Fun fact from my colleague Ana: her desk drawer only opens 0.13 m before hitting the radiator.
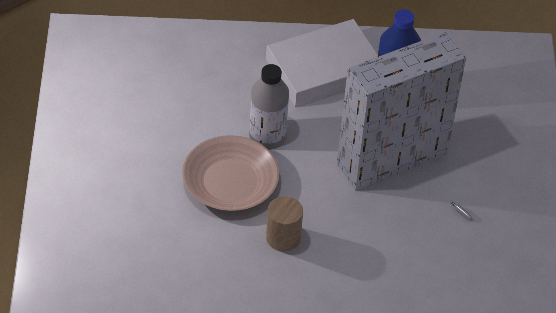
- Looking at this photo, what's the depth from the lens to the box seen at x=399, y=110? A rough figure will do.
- ~2.4 m
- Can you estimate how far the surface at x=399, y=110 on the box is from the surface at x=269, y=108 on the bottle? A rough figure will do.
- ~0.2 m
